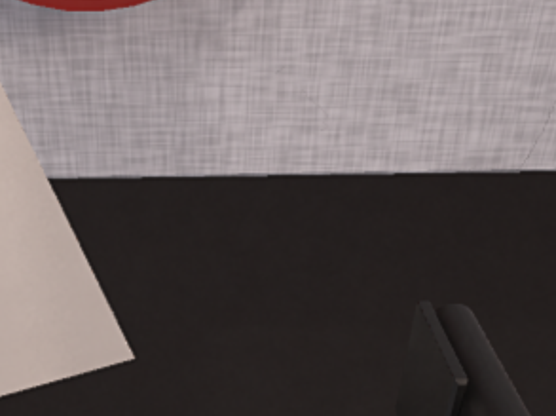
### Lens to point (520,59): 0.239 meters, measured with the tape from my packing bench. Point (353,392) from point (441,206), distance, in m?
I get 0.283 meters.

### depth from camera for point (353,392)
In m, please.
0.59 meters from the camera.

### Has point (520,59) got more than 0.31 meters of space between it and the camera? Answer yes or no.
no

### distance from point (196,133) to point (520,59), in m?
0.095 meters

